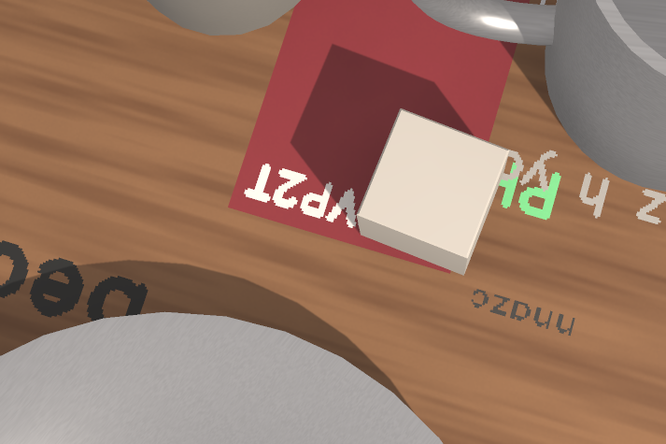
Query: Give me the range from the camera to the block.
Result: approximately 339 millimeters
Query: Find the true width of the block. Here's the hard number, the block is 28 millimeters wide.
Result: 28 millimeters
